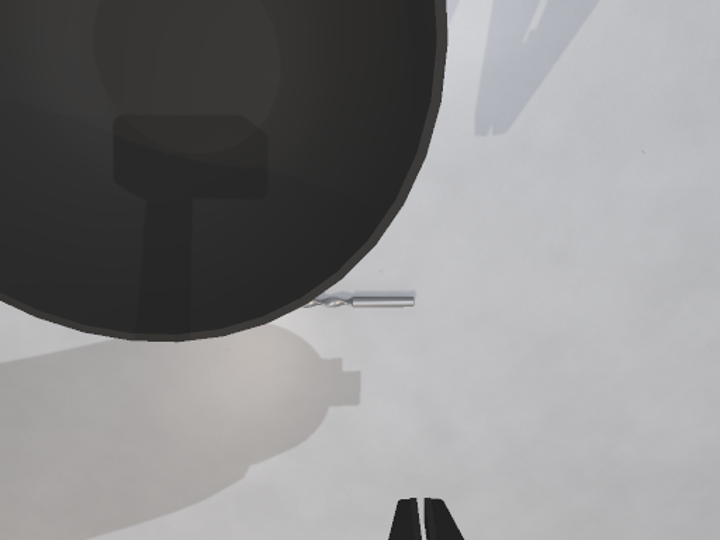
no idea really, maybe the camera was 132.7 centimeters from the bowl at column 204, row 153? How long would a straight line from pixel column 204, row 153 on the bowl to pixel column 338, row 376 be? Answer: A straight line from pixel column 204, row 153 on the bowl to pixel column 338, row 376 would be 12.8 centimeters long.
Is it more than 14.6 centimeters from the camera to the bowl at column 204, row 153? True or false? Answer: True
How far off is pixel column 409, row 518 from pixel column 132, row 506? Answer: The distance from pixel column 132, row 506 to pixel column 409, row 518 is 23.4 centimeters.
